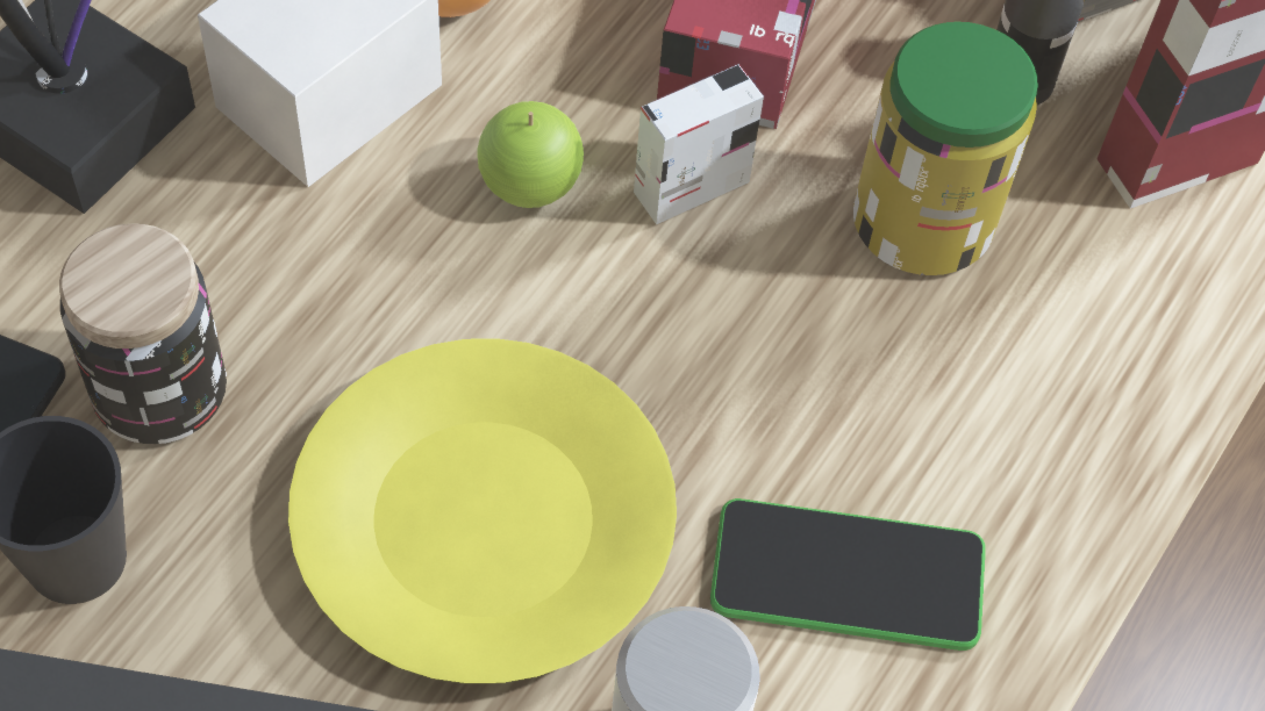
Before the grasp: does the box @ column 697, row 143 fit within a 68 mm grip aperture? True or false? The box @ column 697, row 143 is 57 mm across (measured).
true

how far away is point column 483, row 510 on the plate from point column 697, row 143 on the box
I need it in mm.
around 175 mm

